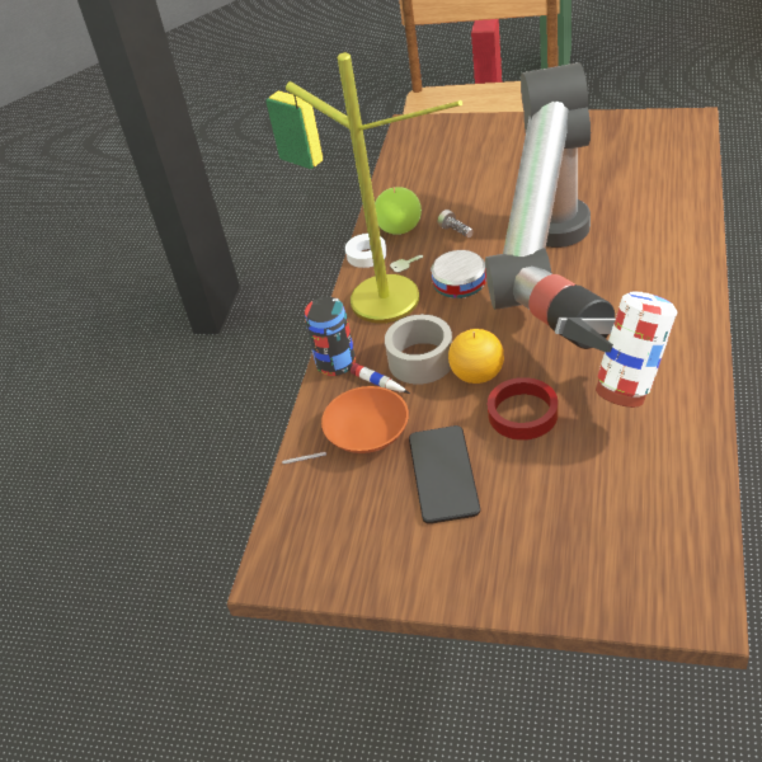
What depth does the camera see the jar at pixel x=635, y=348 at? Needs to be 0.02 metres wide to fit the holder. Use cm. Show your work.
Physical size: about 6.6 cm
Opposite edges: (609, 341), (661, 358)
Apparent size = sqrt((661 - 609)^2 + (358 - 341)^2) = 55 px
Focal length: about 1040 px
Depth = focal length * physical size / apparent size = 1040 * 6.6 / 55 = 124.8 cm
